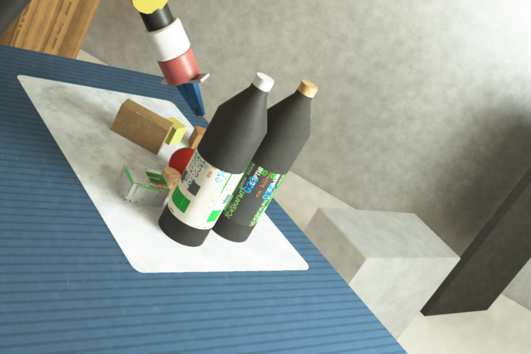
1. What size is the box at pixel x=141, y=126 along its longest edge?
I'd put the box at pixel x=141, y=126 at 0.4 feet.
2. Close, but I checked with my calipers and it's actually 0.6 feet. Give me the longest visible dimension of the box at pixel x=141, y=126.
0.6 feet end to end.
